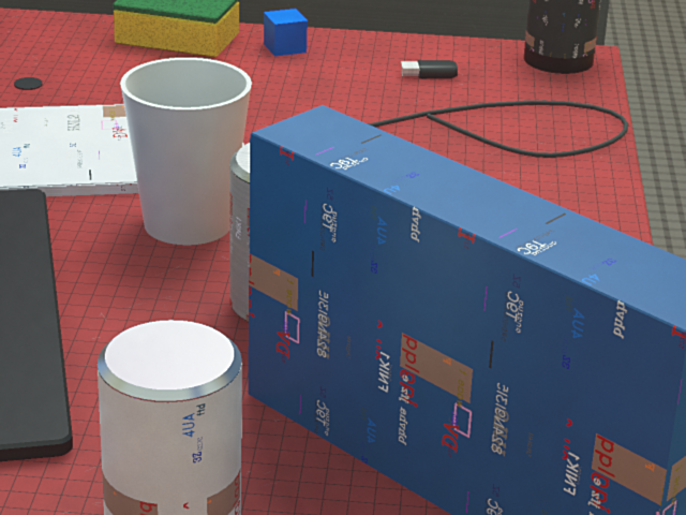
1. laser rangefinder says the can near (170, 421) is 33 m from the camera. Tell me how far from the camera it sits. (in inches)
I think there's been a mix-up: it looks like 32.6 inches, not 33 m.
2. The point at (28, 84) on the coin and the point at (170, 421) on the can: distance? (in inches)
25.8 inches.
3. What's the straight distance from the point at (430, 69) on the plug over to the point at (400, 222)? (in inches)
23.7 inches.
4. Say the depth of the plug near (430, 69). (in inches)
57.2 inches.
